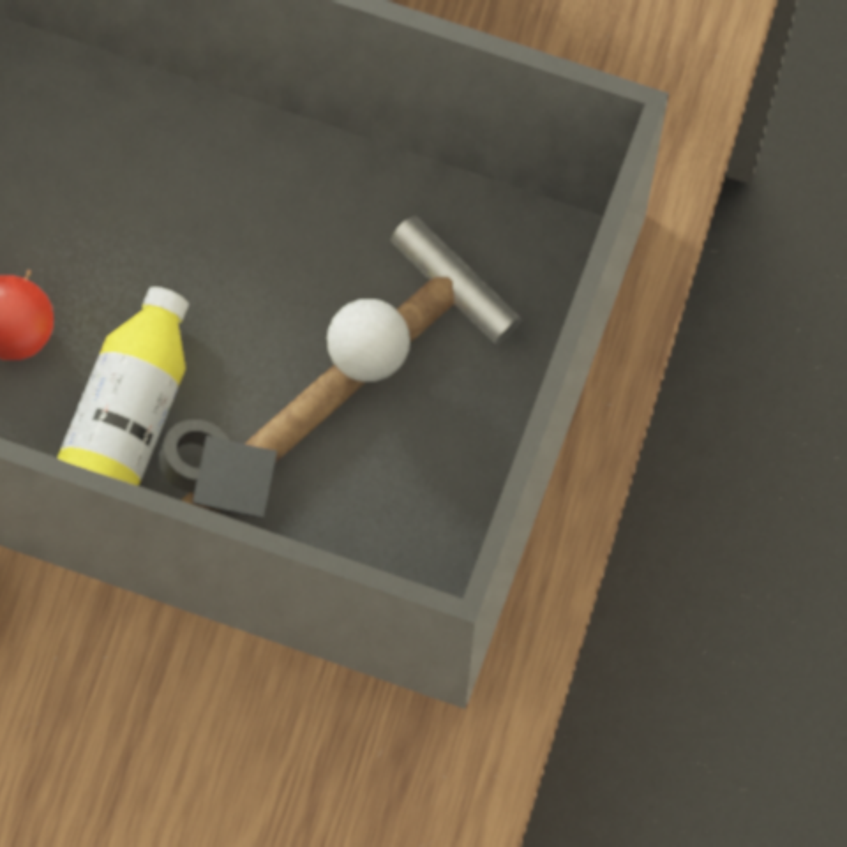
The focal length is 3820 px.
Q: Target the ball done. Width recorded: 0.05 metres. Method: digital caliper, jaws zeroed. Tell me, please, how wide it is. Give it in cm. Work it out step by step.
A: Actual size ≈ 5.0 cm, as given
So the width is 5.0 cm.
